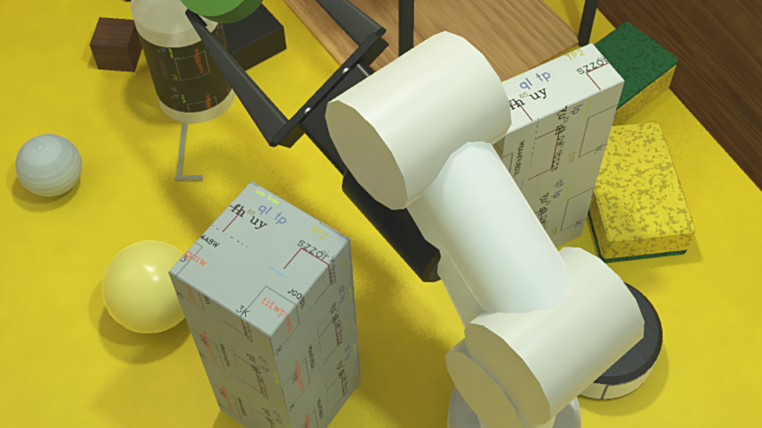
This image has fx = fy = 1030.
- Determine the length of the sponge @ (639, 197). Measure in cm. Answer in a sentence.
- Along its longest axis, the sponge @ (639, 197) measures 11 centimeters.
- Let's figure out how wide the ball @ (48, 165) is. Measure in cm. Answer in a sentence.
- The true width of the ball @ (48, 165) is 5 centimeters.
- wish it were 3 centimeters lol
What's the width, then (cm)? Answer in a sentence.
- The width of the ball @ (48, 165) is 5 centimeters.
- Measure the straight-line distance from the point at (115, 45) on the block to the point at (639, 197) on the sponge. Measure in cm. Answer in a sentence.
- Taking depth into account, the point at (115, 45) on the block and the point at (639, 197) on the sponge are 45 centimeters apart.
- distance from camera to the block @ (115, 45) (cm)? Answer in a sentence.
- The depth of the block @ (115, 45) is 87 centimeters.
